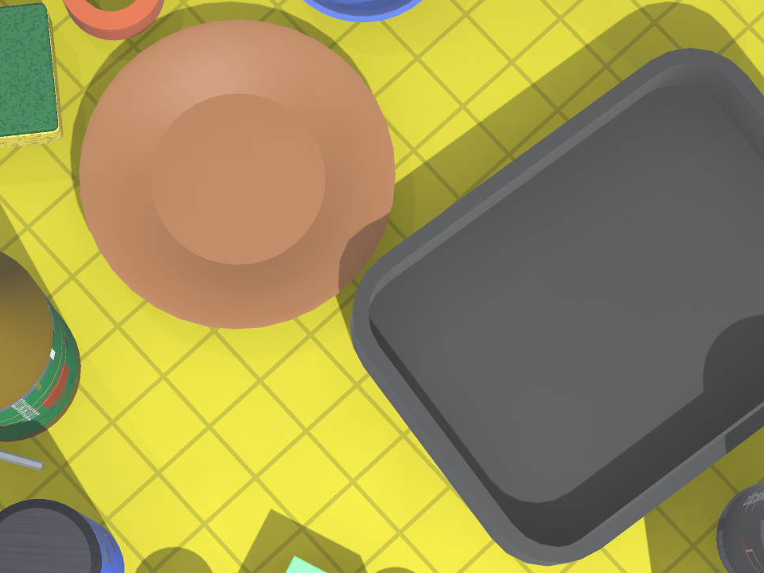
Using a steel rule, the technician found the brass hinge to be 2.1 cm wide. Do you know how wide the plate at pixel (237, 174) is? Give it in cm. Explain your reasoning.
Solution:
Depth ≈ 105.7 cm
Edges: (97, 104), (376, 244)
Size in the image = √((376 − 97)² + (244 − 104)²) = 312 px
Focal length ≈ 2220 px
Actual size = depth × size in the image / focal length = 105.7 × 312 / 2220 = 14.9 cm
